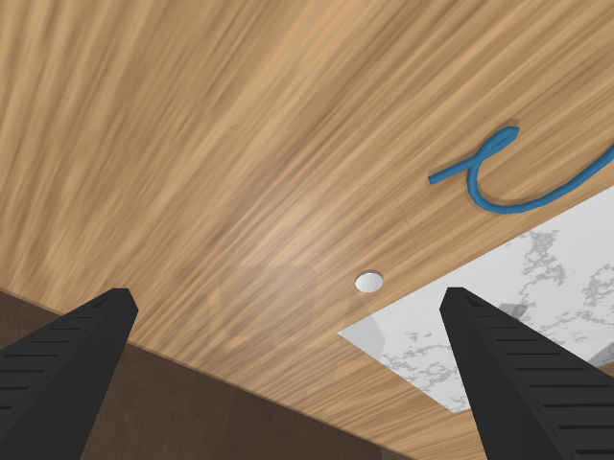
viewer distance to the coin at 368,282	9.7 inches
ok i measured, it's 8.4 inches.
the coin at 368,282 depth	8.4 inches
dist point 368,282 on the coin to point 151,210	5.7 inches
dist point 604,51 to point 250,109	6 inches
